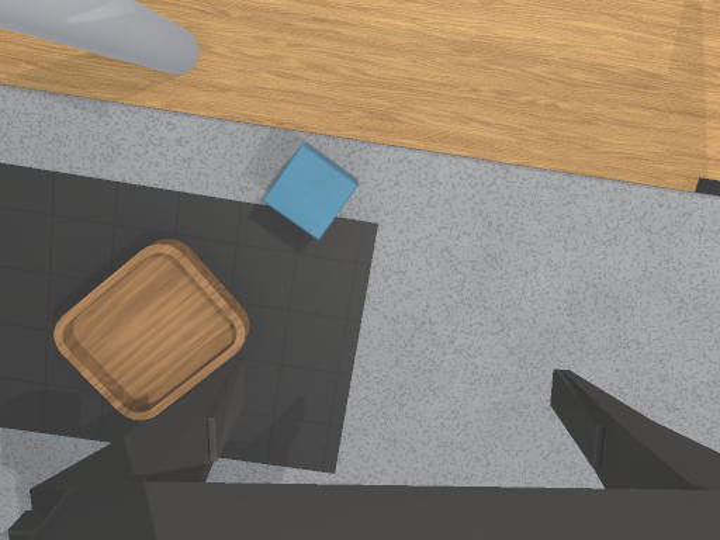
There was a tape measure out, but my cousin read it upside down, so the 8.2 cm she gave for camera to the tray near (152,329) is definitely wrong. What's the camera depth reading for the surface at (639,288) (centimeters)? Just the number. 43.9
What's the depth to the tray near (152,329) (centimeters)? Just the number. 43.7
